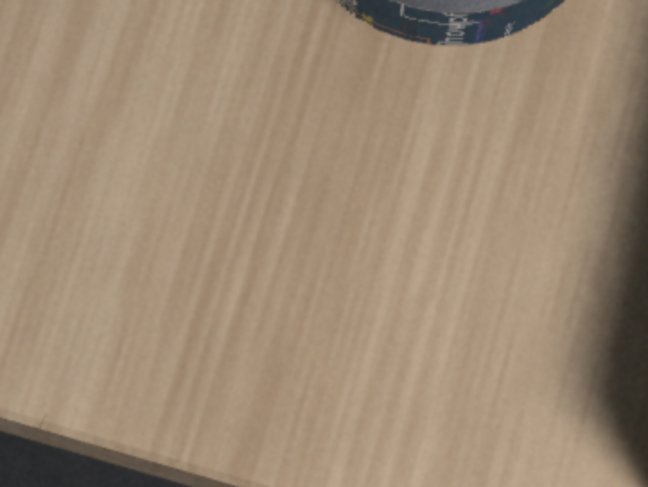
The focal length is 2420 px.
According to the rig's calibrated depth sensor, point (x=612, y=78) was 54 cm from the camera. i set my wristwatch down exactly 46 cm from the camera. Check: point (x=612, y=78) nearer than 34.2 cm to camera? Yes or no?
no

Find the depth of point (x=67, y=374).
approx. 52.2 cm

